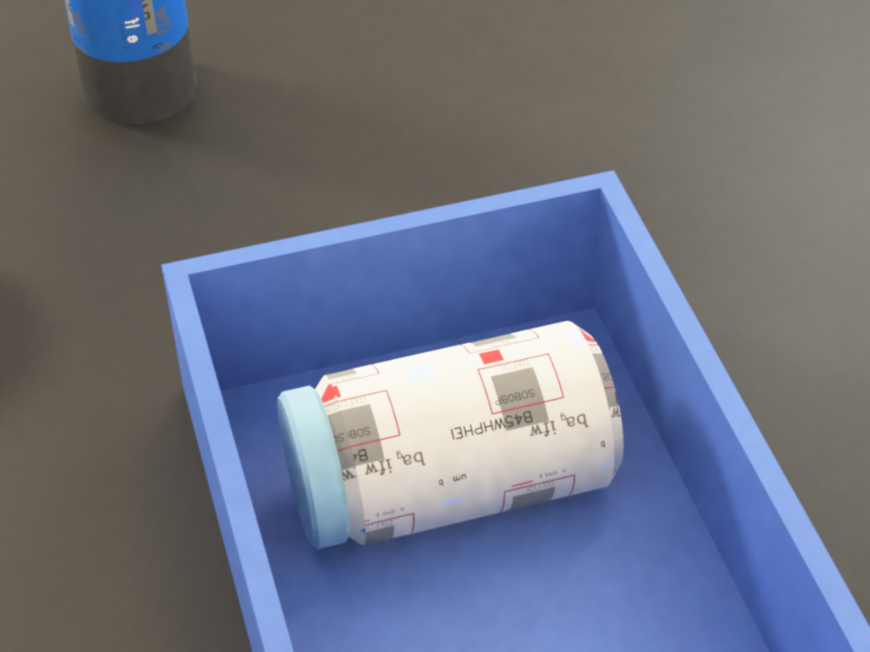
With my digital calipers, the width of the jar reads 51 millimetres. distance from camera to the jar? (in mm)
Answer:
about 535 millimetres
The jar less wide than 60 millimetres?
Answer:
yes
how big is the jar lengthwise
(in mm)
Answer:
about 101 millimetres
